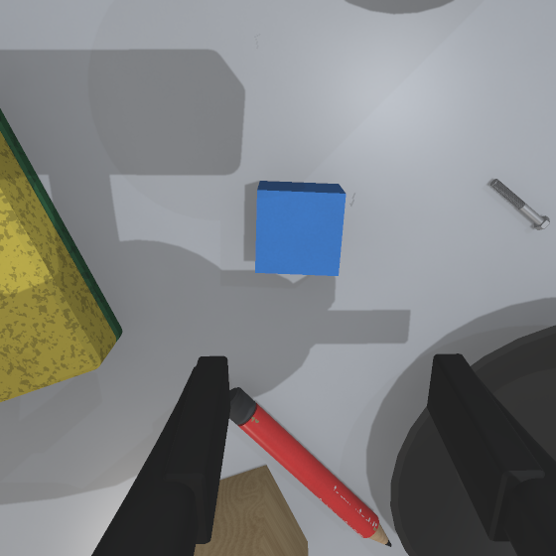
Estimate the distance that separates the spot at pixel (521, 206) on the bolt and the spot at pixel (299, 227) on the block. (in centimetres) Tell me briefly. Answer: It's about 7.8cm.
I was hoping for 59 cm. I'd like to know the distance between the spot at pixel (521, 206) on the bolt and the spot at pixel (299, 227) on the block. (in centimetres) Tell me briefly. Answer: That's roughly 7.8cm.
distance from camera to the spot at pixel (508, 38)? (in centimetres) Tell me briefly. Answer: 14.2cm from the camera.
